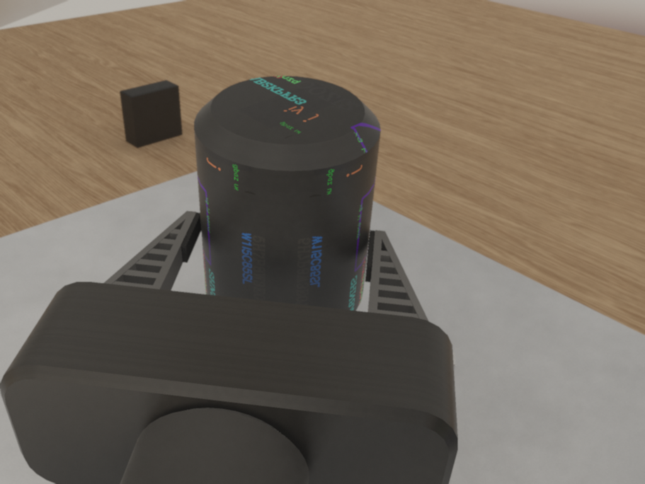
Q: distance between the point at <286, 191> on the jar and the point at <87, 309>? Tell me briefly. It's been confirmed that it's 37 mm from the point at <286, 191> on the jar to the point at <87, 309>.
37 mm
